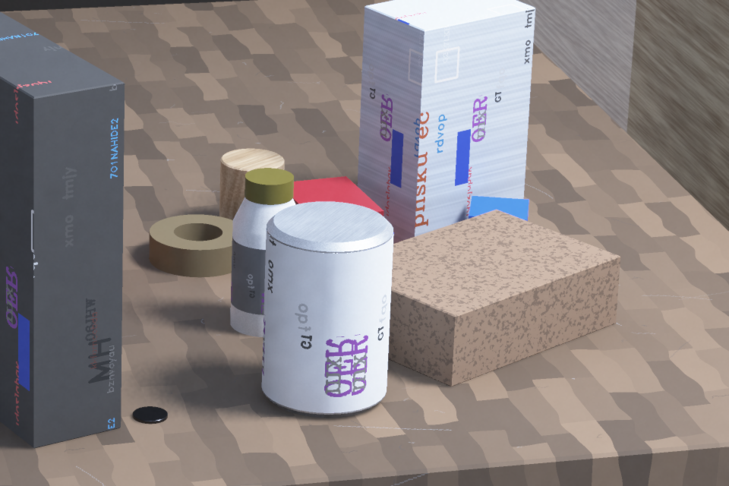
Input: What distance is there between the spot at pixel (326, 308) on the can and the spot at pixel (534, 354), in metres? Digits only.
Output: 0.18
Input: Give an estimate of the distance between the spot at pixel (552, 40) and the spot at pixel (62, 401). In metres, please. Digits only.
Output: 3.91
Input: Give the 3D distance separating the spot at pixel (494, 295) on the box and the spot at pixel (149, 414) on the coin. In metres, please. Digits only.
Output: 0.23
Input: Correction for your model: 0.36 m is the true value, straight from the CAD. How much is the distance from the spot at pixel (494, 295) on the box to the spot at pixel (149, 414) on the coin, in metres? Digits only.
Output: 0.36
